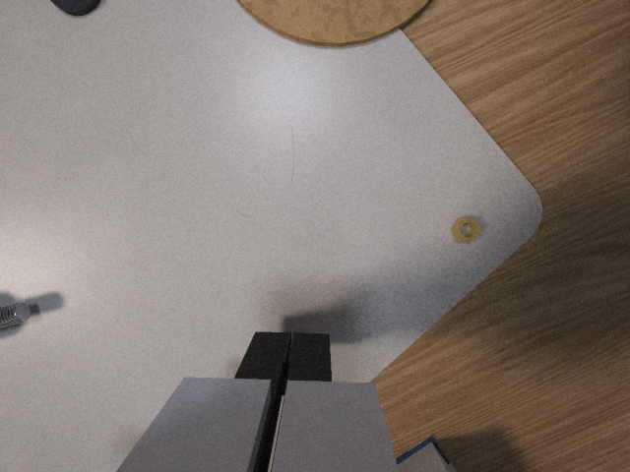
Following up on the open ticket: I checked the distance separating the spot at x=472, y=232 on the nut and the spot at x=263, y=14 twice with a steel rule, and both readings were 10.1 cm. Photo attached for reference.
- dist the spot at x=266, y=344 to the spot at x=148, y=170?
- 7.1 cm
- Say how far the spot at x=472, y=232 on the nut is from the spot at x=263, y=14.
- 10.1 cm
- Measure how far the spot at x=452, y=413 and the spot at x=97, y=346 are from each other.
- 13.1 cm
